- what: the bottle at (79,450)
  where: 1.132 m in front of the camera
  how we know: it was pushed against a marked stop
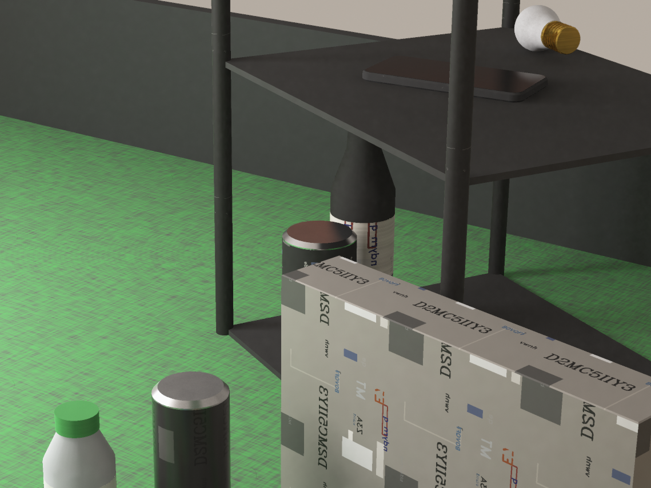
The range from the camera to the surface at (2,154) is 2.192 m.
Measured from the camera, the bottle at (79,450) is 1.132 m away.
